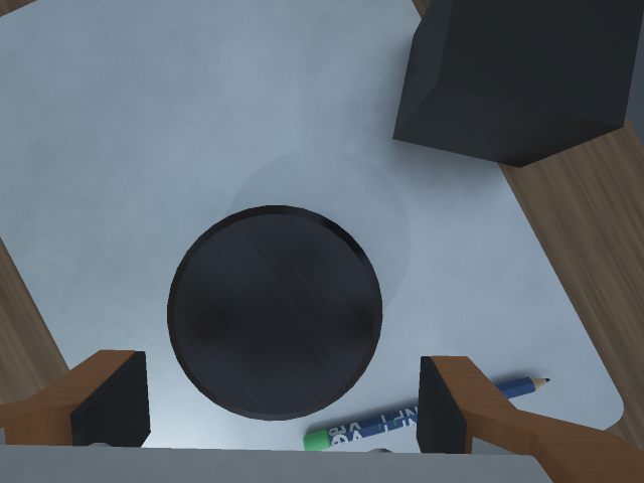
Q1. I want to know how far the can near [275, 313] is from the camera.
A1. Approximately 15.6 centimetres.

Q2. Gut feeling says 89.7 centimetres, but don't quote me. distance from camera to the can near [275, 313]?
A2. Approximately 15.6 centimetres.

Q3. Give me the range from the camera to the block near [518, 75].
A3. Approximately 13.5 centimetres.

